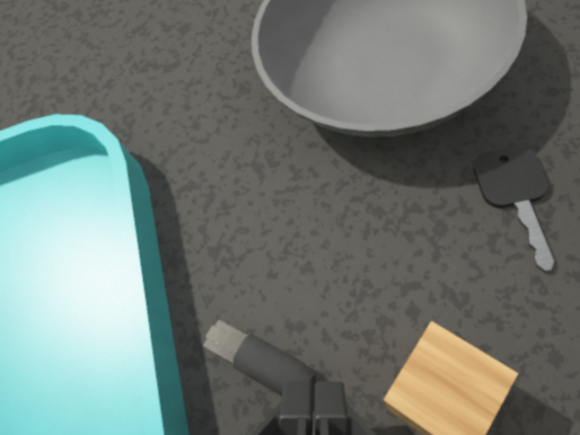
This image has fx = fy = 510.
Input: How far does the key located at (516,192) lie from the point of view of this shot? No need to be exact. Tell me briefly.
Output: 8 inches from the camera.
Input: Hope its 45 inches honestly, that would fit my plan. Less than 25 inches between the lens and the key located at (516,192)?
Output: yes
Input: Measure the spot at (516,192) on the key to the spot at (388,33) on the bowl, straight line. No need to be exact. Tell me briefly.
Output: I get 4 inches.
